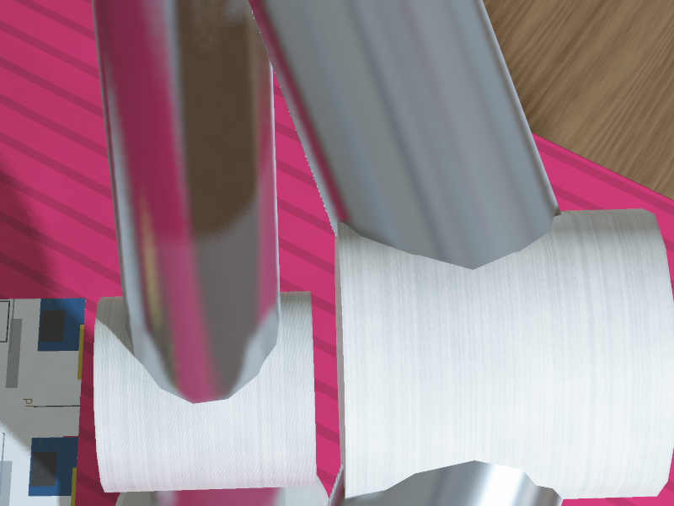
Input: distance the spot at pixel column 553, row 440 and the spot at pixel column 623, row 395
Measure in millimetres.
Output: Approx. 24 millimeters.
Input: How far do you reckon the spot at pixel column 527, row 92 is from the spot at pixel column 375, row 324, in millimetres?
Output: Approx. 1837 millimeters.
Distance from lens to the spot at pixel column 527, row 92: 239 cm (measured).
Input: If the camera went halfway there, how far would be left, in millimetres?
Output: 1195 millimeters.
